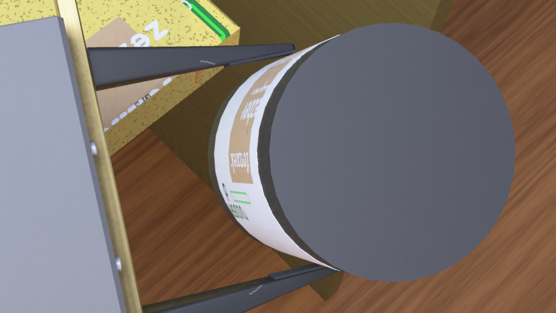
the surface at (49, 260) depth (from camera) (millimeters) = 305
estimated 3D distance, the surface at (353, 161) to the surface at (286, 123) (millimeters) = 20
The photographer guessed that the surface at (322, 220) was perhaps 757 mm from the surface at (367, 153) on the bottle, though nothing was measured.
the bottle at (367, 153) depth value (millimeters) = 281
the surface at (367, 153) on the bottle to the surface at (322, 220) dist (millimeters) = 21
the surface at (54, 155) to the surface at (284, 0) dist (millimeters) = 560
